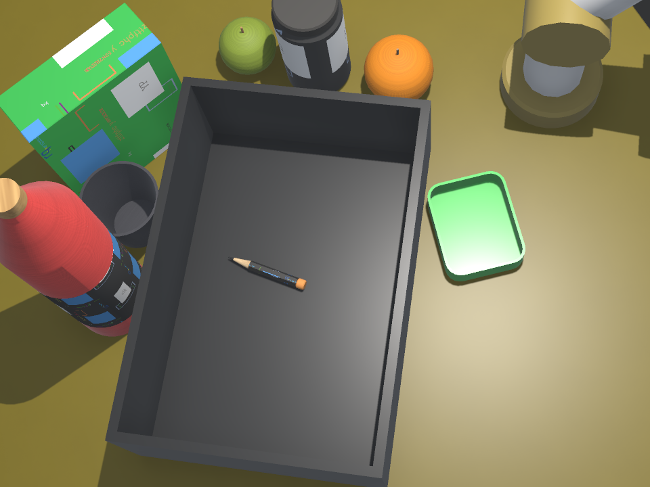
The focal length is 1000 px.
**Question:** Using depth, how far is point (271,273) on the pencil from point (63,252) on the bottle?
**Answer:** Estimated: 10.8 inches.

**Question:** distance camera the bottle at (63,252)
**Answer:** Estimated at 34.4 inches.

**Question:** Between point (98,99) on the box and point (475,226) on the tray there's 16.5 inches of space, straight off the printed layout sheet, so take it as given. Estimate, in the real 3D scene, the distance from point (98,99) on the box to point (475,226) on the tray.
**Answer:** I get 16.5 inches.

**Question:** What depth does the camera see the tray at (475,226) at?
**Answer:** The camera is 43.2 inches from the tray at (475,226).

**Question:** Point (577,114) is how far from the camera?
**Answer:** That's 43.5 inches.

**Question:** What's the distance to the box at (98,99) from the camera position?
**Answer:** Depth: 39.4 inches.

